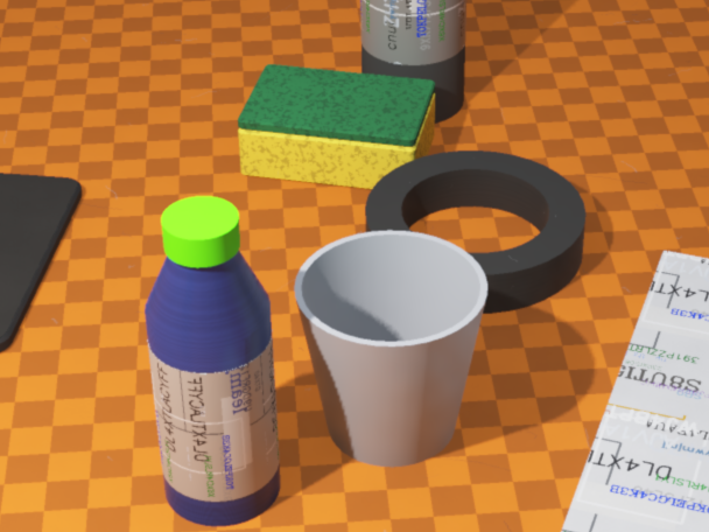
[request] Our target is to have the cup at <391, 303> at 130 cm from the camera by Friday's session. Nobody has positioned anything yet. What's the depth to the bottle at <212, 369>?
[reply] Approximately 69.7 cm
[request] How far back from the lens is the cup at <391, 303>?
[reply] Approximately 80.1 cm
